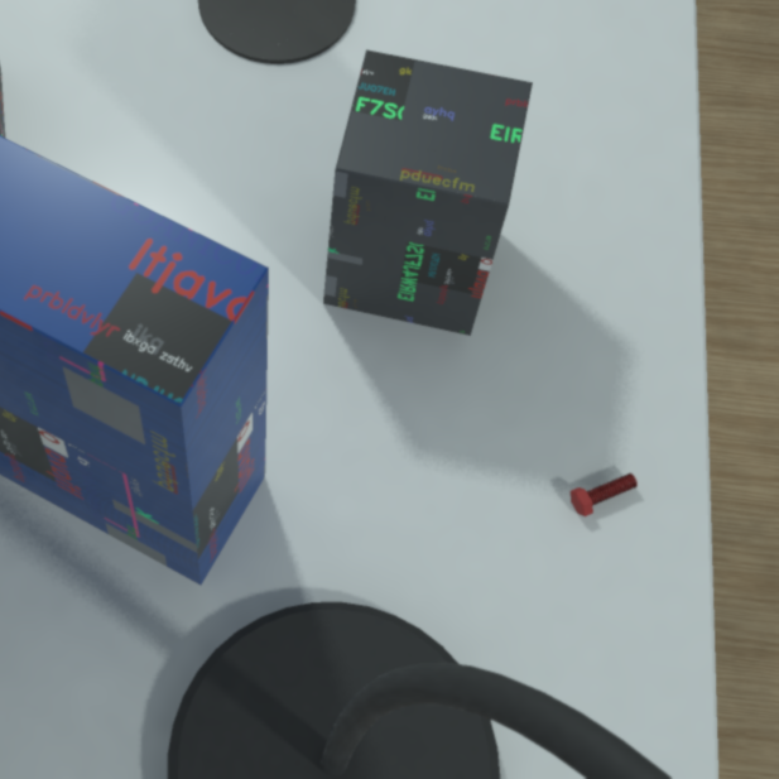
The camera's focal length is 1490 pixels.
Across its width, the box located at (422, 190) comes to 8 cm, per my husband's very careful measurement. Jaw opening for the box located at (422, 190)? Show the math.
Physical span = 8.0 cm, as given
No estimate is needed, so the answer is 8.0 cm.
